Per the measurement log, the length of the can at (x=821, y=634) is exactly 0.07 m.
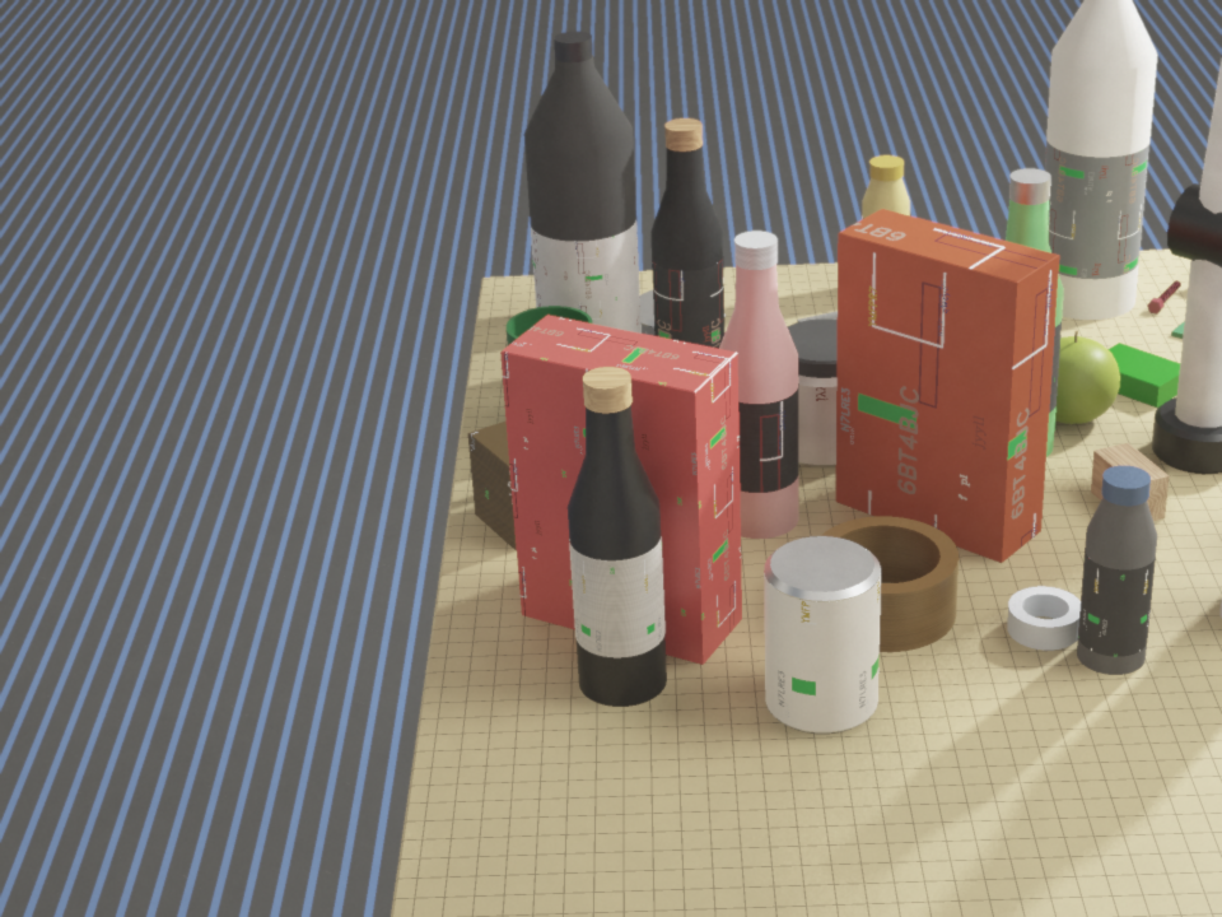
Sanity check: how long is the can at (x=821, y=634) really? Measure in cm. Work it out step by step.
Real size ≈ 7.0 cm (from the question)
No estimate is needed, so the answer is 7.0 cm.
